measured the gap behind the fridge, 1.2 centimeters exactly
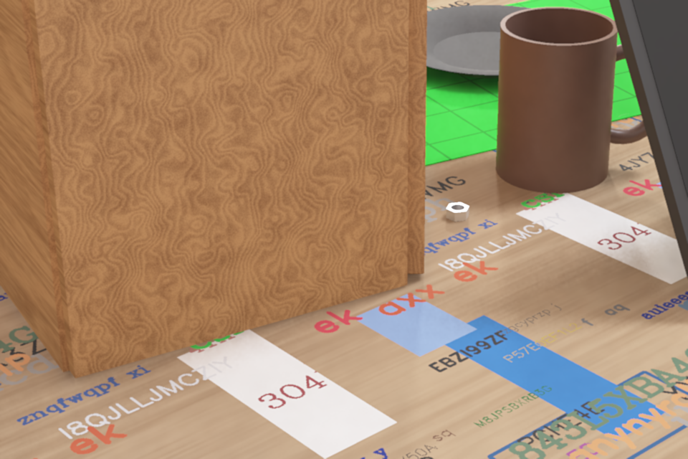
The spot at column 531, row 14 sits 101.4 centimeters from the camera.
